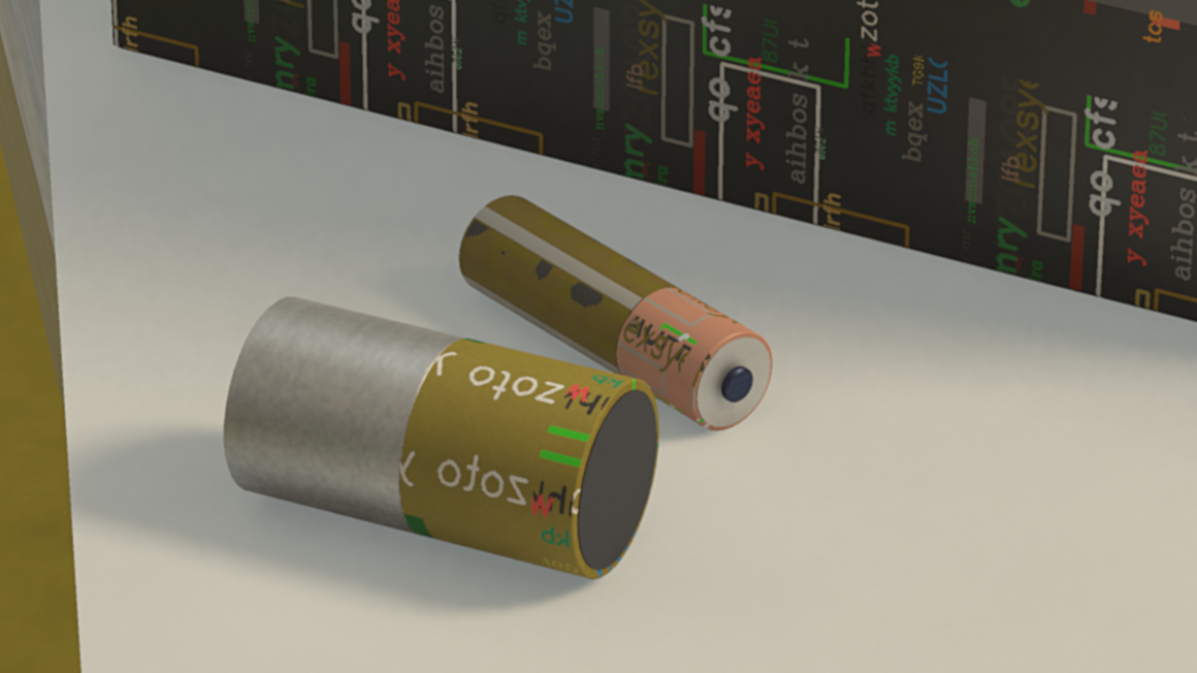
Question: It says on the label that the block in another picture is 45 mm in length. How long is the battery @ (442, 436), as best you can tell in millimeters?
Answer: 55

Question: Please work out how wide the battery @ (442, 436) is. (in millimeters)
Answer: 26

